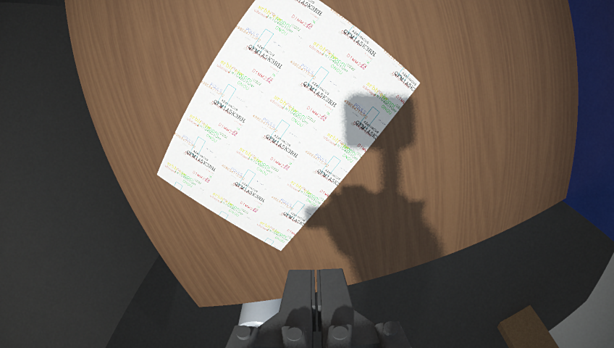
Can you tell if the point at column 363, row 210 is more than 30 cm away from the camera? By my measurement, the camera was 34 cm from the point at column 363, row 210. Yes
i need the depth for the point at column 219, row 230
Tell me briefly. That's 35 cm.
